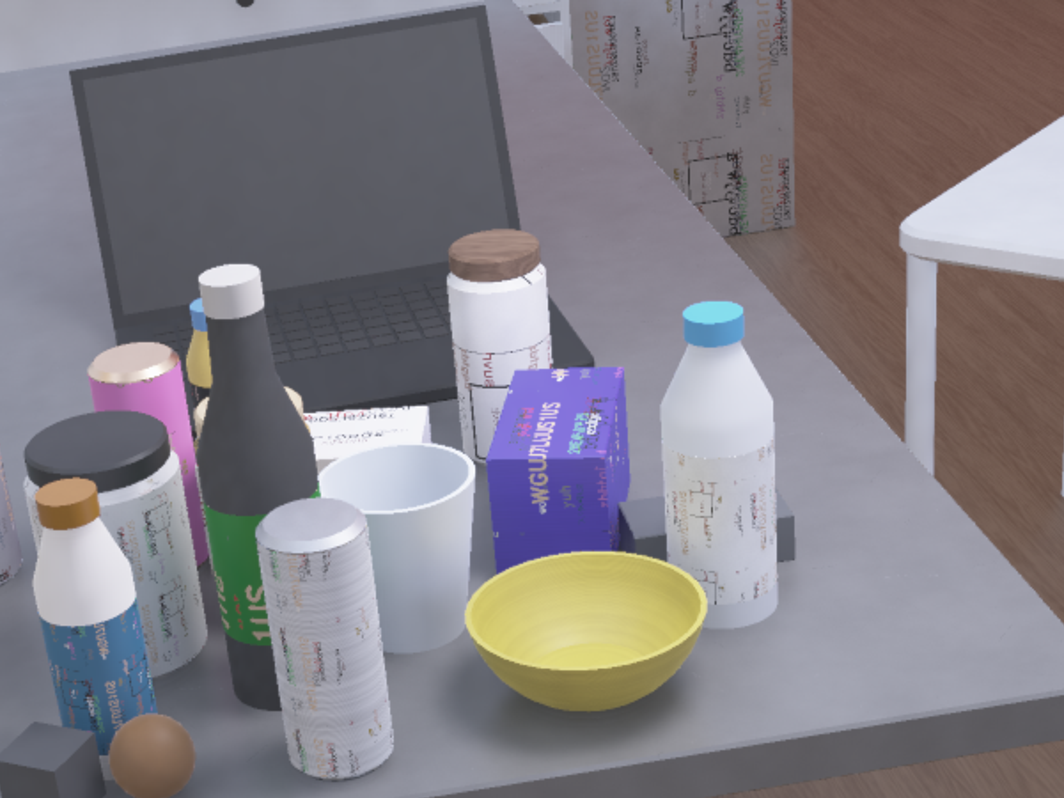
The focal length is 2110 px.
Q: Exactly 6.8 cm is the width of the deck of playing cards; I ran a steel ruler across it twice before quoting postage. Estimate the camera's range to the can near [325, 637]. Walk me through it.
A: Physical size: about 5.2 cm
Edge pixels: (274, 647), (381, 631)
Size in the image = sqrt((381 - 274)^2 + (647 - 631)^2) = 108 px
Distance from the camera = focal length * physical size / size in the image = 2110 * 5.2 / 108 = 101.6 cm
